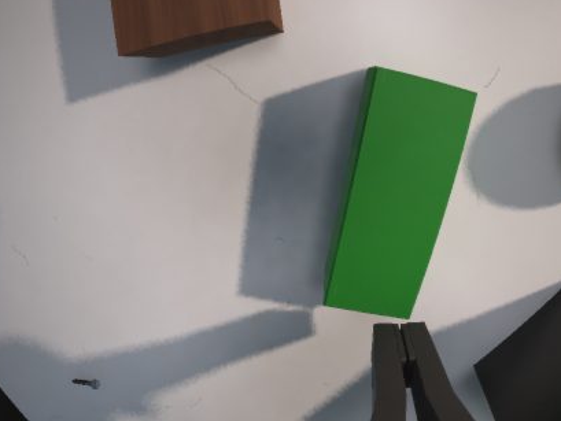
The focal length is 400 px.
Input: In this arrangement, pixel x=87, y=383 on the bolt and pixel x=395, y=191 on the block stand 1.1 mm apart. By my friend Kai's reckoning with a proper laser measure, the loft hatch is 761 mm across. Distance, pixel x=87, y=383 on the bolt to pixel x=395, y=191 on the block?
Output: 1.1 mm can't be right. It looks like about 178 mm.
